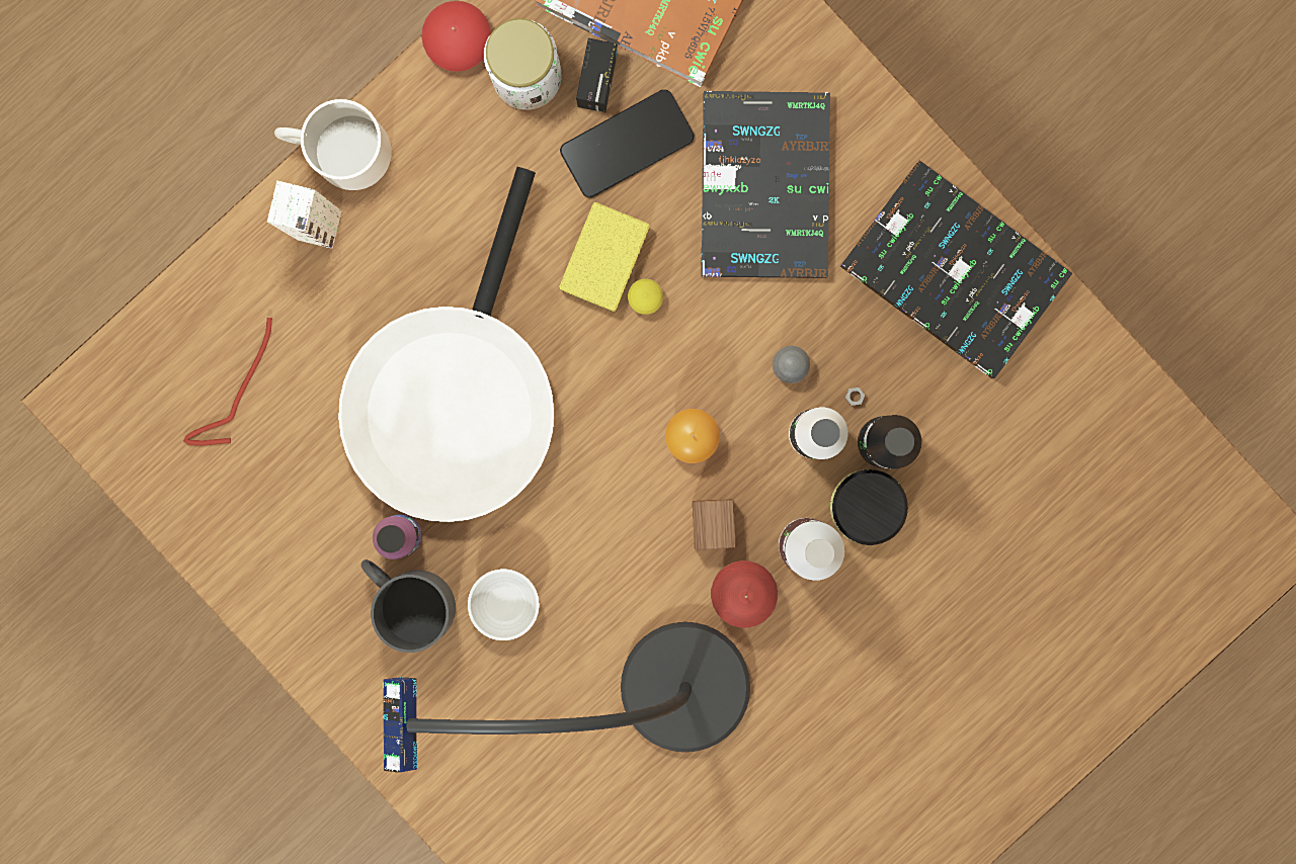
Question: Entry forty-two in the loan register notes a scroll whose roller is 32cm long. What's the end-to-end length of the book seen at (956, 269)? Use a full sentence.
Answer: The span of the book seen at (956, 269) along its longest direction is 21cm.

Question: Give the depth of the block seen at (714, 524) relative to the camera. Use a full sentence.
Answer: The distance from the camera to the block seen at (714, 524) is 245cm.

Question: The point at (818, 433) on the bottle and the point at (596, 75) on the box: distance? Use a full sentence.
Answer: The point at (818, 433) on the bottle and the point at (596, 75) on the box are 47cm apart.

